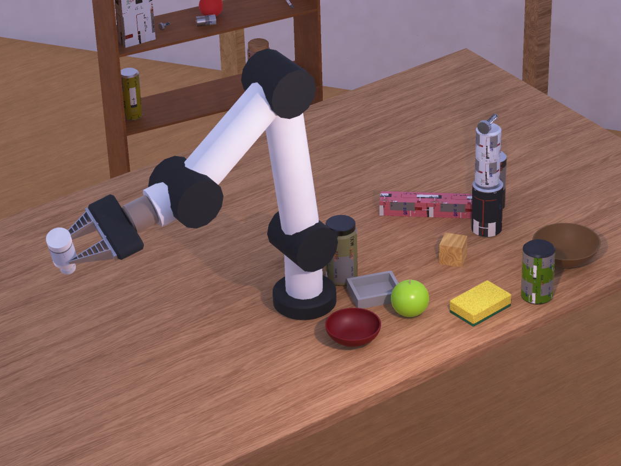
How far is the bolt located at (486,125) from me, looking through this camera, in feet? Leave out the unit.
12.8
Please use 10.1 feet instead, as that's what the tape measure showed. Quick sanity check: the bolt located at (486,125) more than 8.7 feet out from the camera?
yes
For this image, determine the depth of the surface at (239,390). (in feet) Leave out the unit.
9.4
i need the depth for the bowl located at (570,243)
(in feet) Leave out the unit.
10.4
